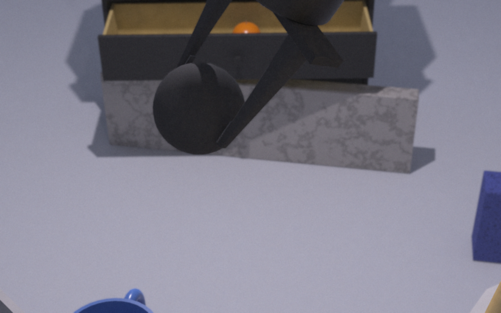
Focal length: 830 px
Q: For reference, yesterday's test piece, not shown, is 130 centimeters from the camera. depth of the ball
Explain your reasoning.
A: Physical span ≈ 4.8 cm
Opposite edges: (156, 88), (228, 122)
Apparent span = √((228 − 156)² + (122 − 88)²) = 80 px
Depth = focal length × physical span ÷ apparent span = 830 × 4.8 ÷ 80 = 49.8 cm
